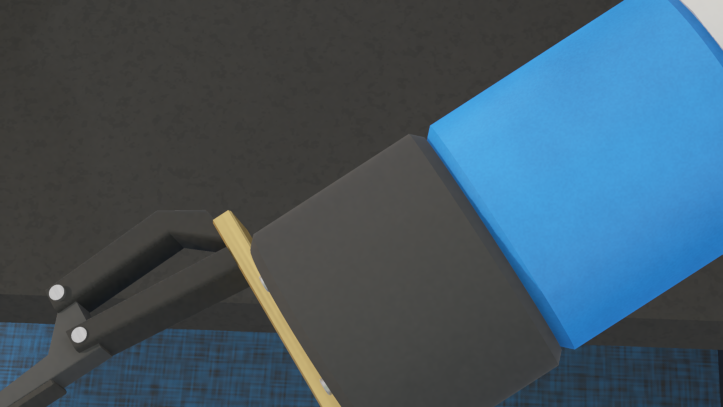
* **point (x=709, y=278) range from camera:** 89.6 cm
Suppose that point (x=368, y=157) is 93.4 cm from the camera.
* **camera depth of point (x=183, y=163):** 93.3 cm
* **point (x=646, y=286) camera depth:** 51.3 cm
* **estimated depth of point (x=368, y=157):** 93.4 cm
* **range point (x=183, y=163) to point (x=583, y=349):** 69.5 cm
